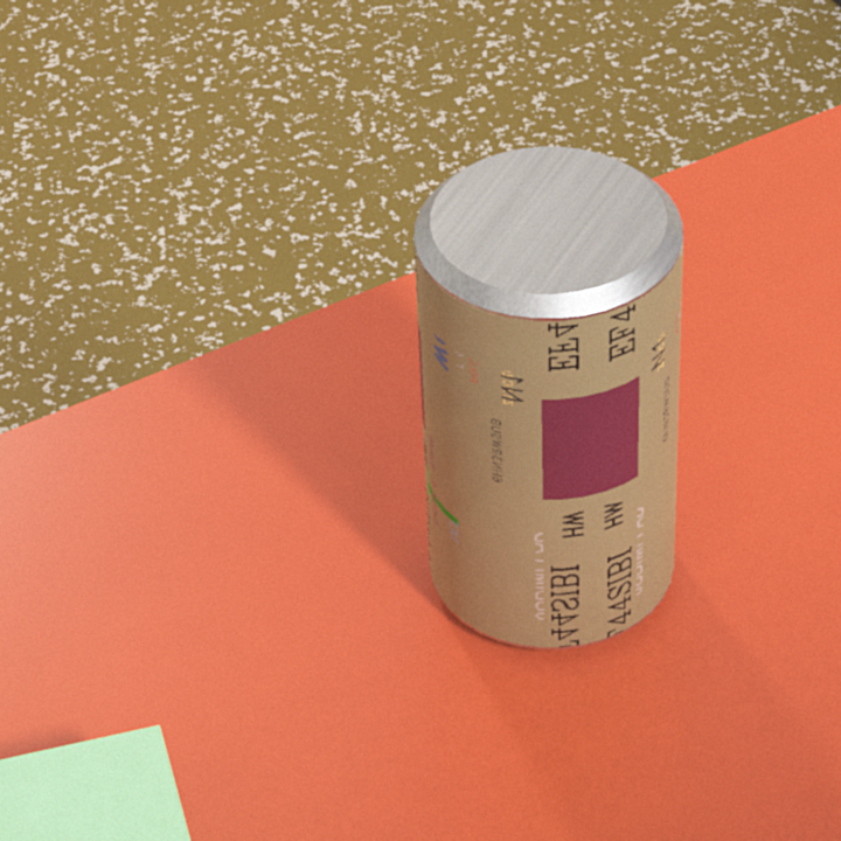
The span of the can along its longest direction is 0.13 metres.
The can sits 0.73 metres from the camera.
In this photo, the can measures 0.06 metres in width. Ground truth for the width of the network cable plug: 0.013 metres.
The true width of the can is 0.06 metres.
